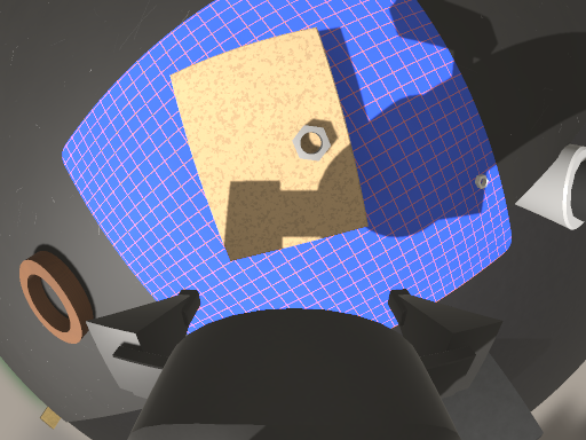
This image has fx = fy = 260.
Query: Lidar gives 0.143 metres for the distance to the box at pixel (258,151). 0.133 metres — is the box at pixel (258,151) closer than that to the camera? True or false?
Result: False
